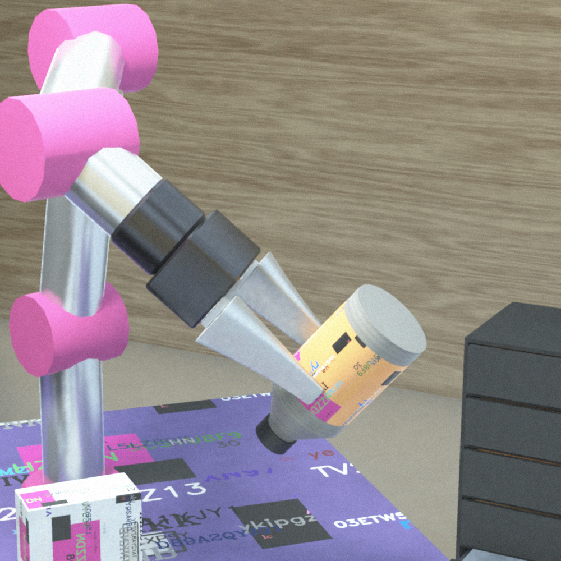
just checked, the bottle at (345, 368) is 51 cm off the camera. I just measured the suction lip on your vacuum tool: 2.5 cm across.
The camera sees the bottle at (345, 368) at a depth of 51 cm.
